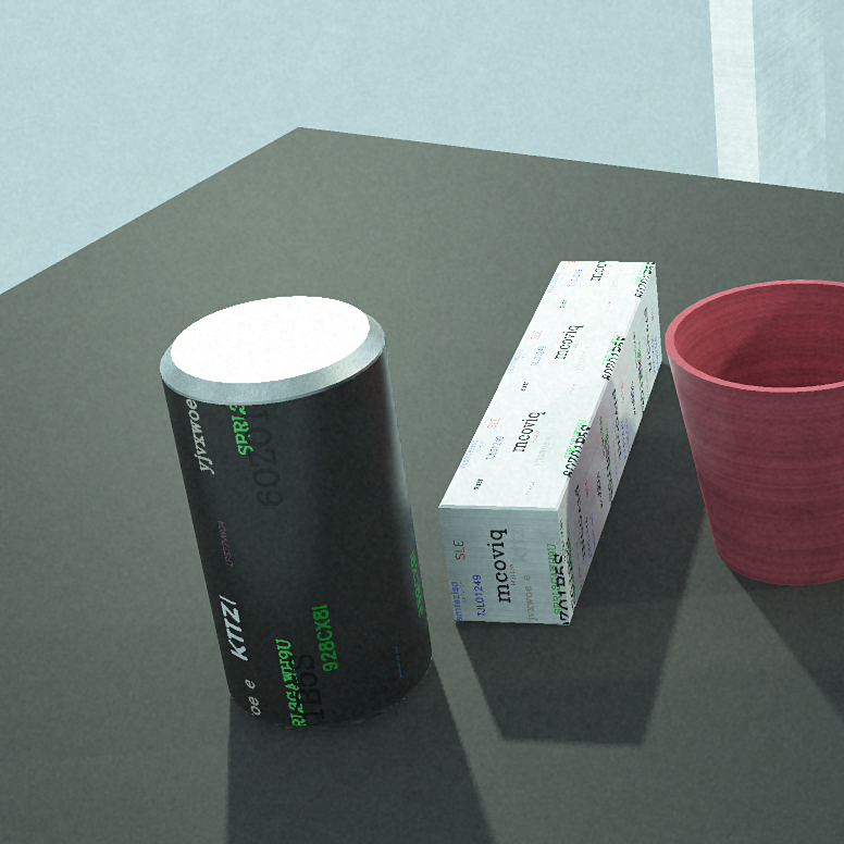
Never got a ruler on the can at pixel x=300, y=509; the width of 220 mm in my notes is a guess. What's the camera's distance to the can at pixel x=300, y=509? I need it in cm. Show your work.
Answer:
True span ≈ 6.4 cm
Endpoints: (196, 536), (407, 490)
Span in pixels = √((407 − 196)² + (536 − 490)²) = 216 px
Focal length ≈ 1950 px
Depth = focal length × true span ÷ span in pixels = 1950 × 6.4 ÷ 216 = 57.8 cm
